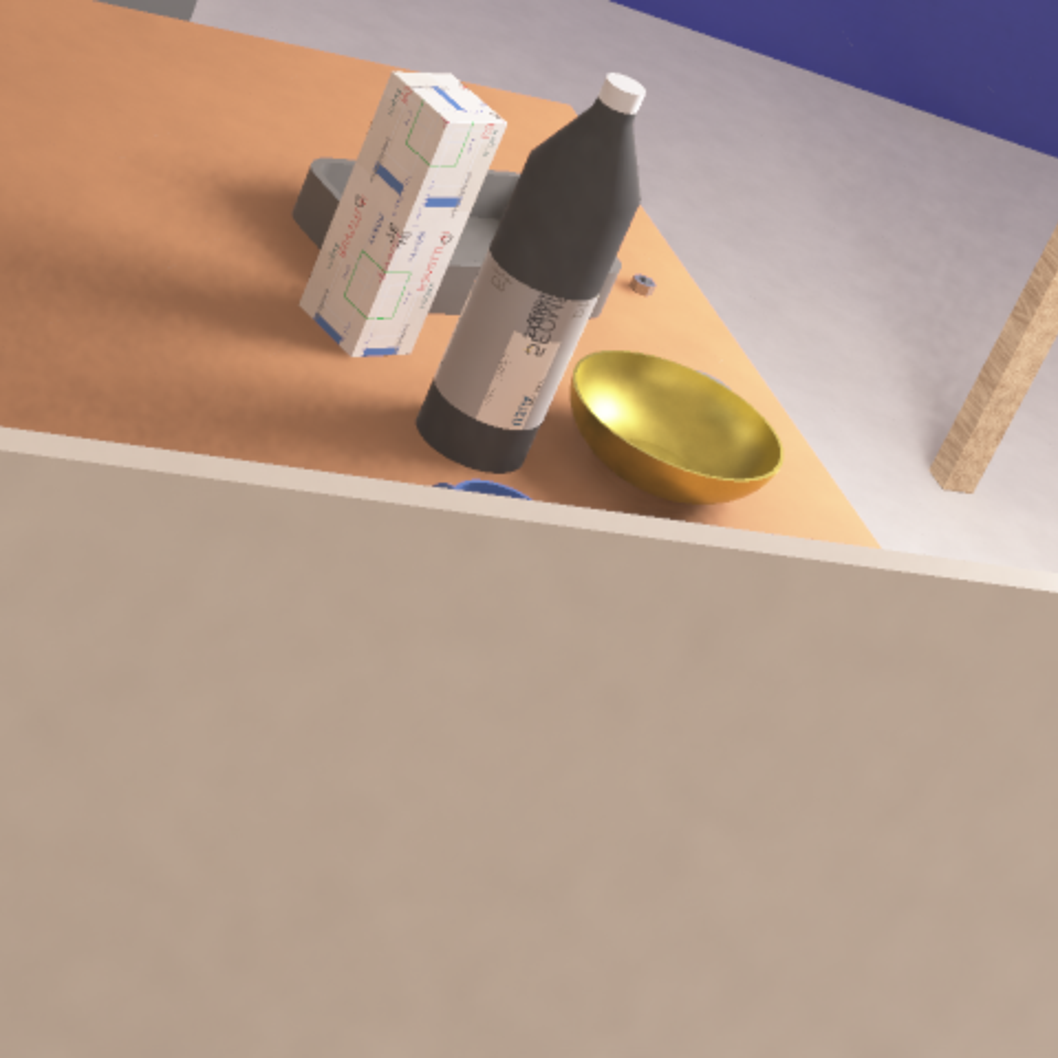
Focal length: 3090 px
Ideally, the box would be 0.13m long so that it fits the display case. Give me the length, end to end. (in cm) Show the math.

Depth ≈ 235.2 cm
Edge pixels: (347, 352), (456, 79)
Size in the image = √((456 − 347)² + (352 − 79)²) = 294 px
Actual size = depth × size in the image ÷ focal length = 235.2 × 294 ÷ 3090 = 22.4 cm
